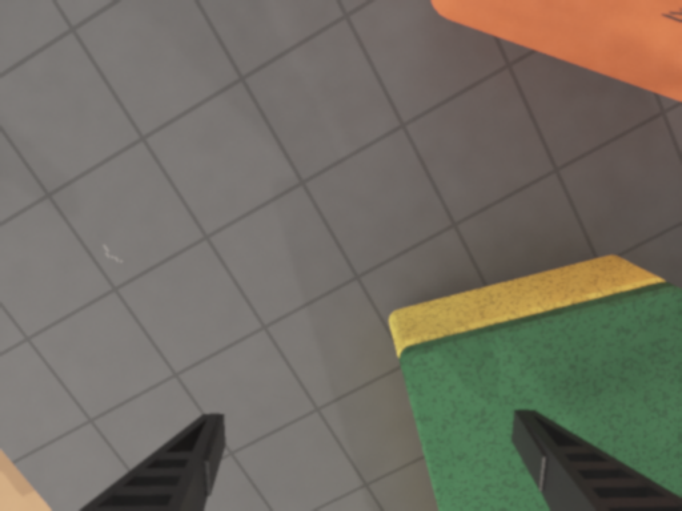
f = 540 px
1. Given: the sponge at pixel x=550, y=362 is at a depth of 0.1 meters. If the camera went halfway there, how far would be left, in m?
0.05 meters.
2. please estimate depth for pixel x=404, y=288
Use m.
Approx. 0.122 meters.
